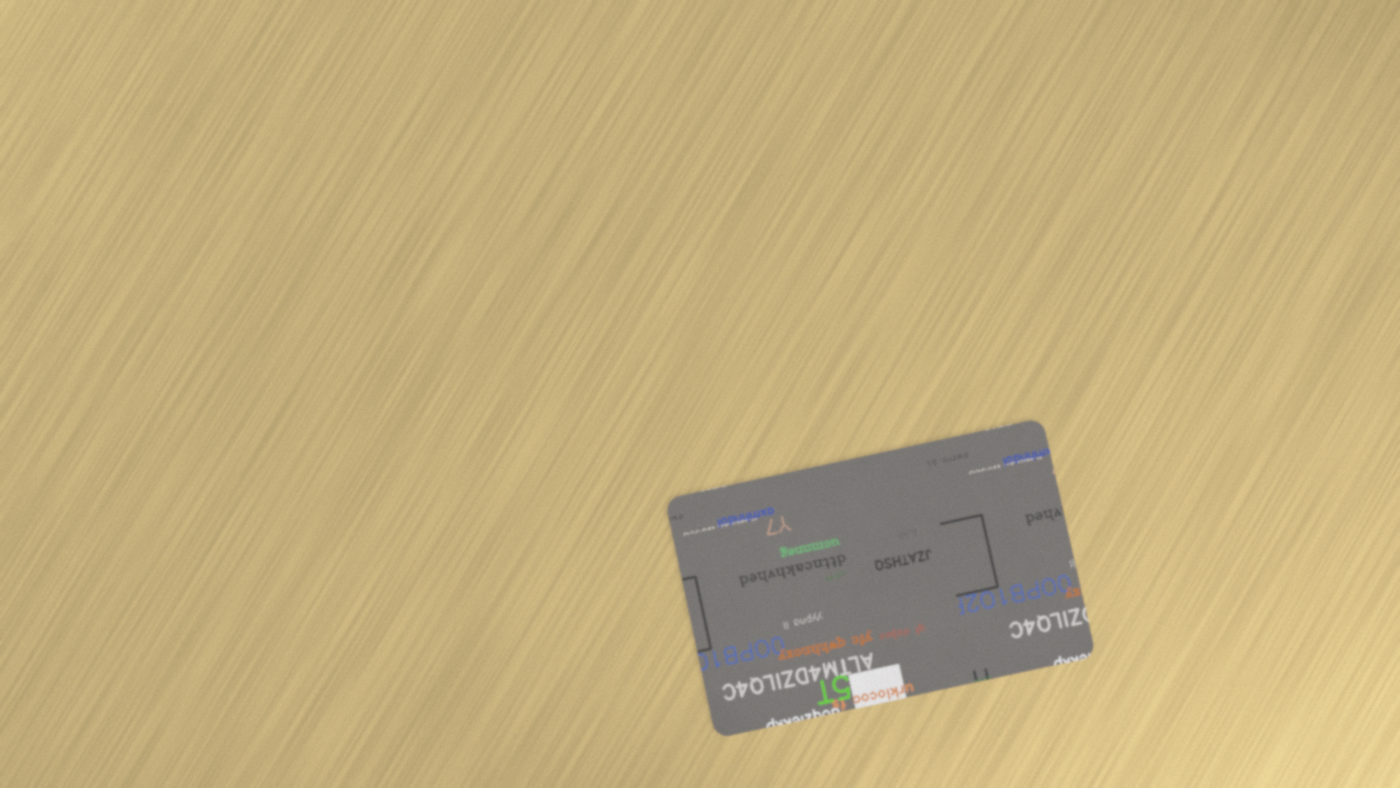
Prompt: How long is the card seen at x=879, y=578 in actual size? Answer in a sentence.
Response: The span of the card seen at x=879, y=578 along its longest direction is 8.6 centimeters.

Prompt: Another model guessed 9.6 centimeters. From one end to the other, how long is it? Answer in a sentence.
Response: The overall length of the card seen at x=879, y=578 works out to 8.6 centimeters.

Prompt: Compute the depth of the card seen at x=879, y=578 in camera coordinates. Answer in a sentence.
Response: The camera is separated from the card seen at x=879, y=578 by 50 centimeters.

